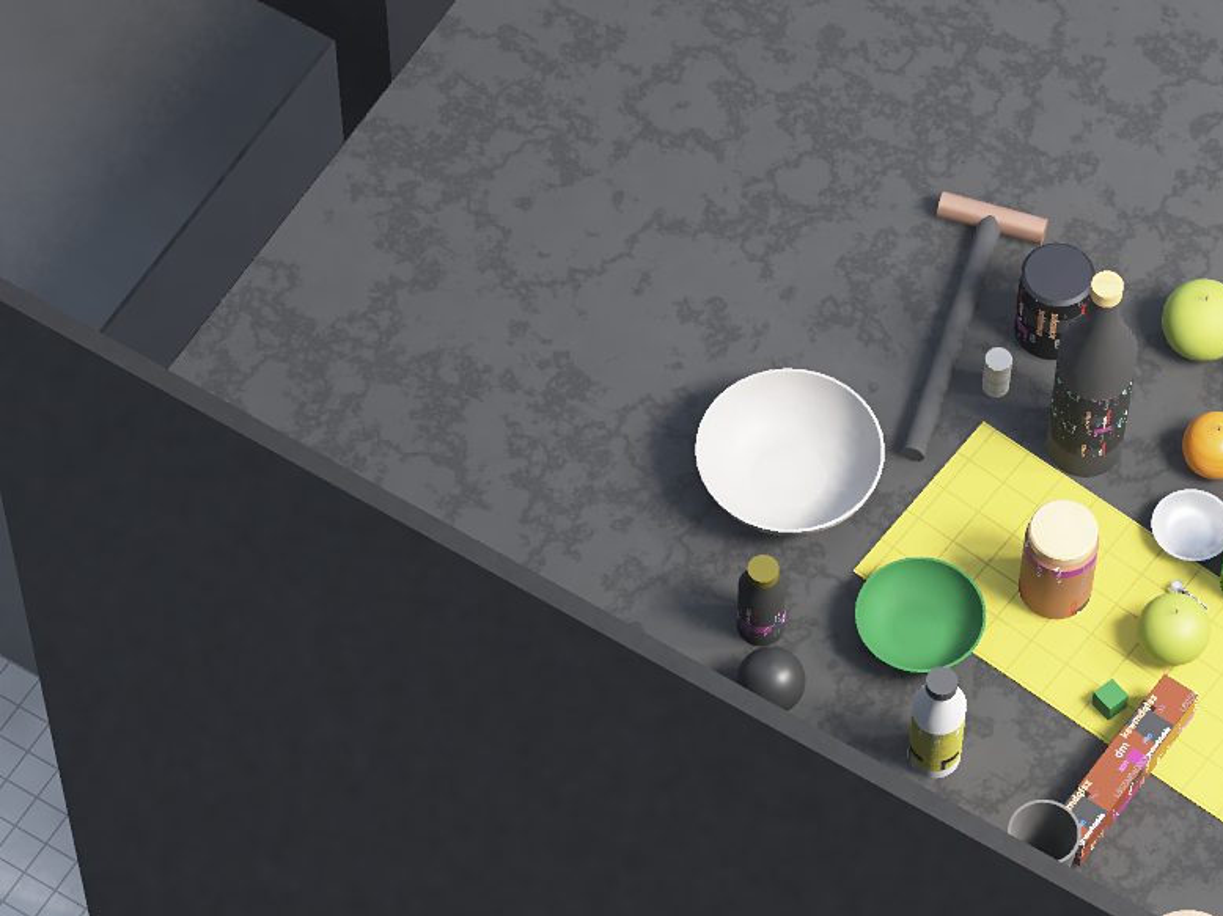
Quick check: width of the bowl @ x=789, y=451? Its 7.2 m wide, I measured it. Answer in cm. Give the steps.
7.2 m can't be right, so I'll go by the picture.
Depth ≈ 530.0 cm
Opposite edges: (697, 452), (884, 452)
Apparent size = 884 - 697 = 187 px
Focal length ≈ 5390 px
Actual size = depth · apparent size / focal length = 530.0 · 187 / 5390 = 18.4 cm
